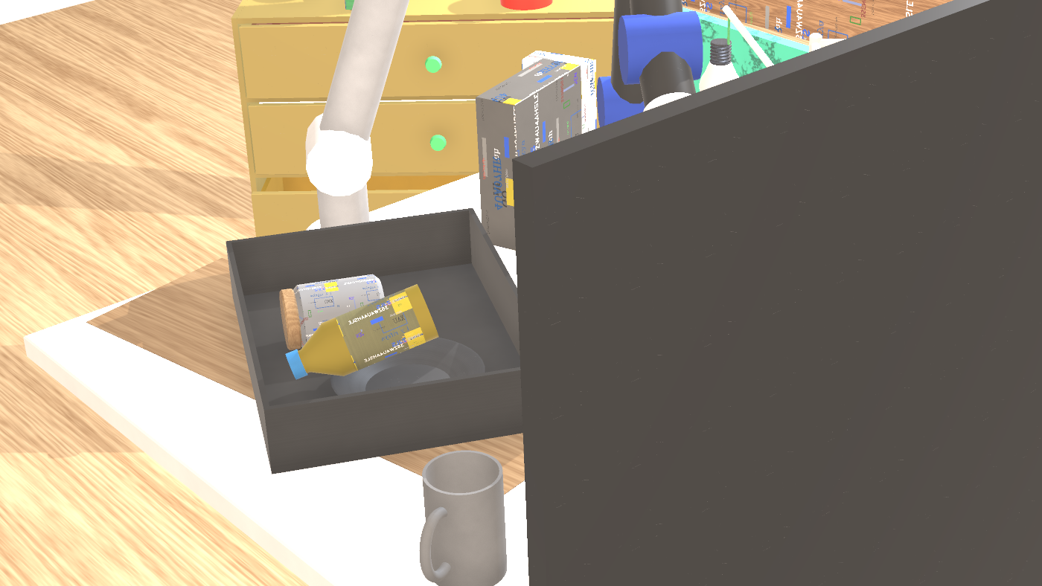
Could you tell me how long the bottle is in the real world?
0.16 m
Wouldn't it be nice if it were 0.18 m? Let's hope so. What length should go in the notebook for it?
0.16 m
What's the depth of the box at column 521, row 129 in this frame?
2.05 m
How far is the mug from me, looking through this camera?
1.47 m
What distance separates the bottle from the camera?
1.78 m
